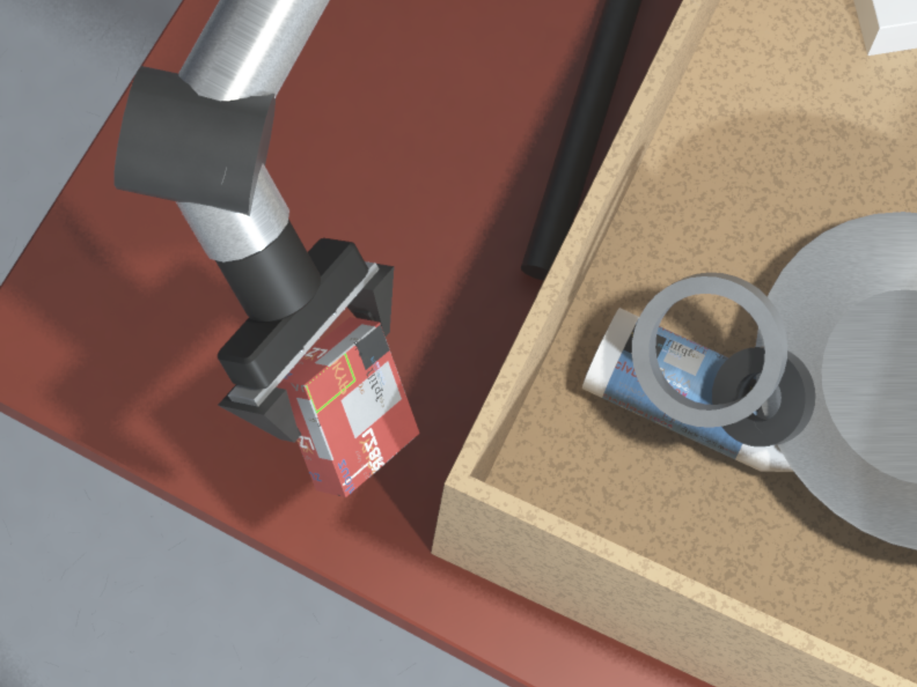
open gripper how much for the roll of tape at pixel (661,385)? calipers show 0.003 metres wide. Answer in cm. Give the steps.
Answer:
0.003 metres can't be right, so I'll go by the picture.
Depth ≈ 210.6 cm
Edge pixels: (647, 396), (771, 303)
Apparent size = √((771 - 647)² + (396 - 303)²) = 155 px
Focal length ≈ 3280 px
True size = depth · apparent size / focal length = 210.6 · 155 / 3280 = 10.0 cm
